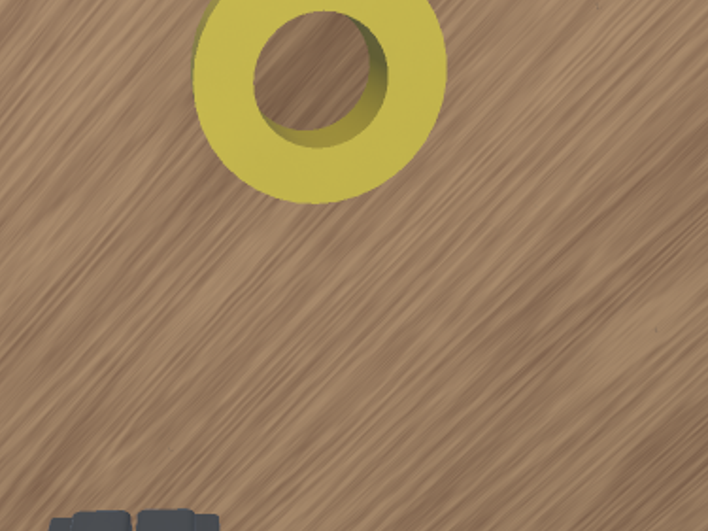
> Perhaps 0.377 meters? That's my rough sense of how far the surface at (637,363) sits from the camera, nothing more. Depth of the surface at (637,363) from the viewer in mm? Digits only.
270
